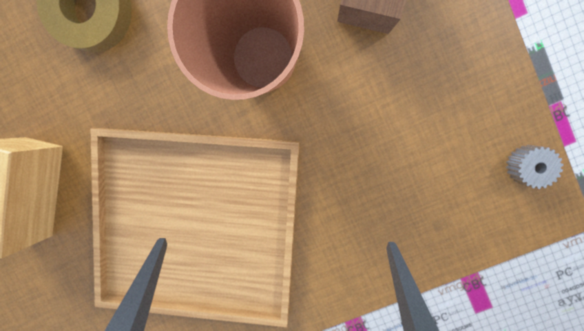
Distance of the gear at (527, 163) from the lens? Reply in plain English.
I'd say 269 millimetres.

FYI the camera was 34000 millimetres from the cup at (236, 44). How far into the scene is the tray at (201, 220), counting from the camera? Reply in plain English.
It's roughly 315 millimetres from the lens.

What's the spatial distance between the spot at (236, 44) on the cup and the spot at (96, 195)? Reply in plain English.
About 184 millimetres apart.

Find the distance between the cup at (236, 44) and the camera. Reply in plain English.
About 288 millimetres, going by the photo. Is 34000 millimetres a typo?

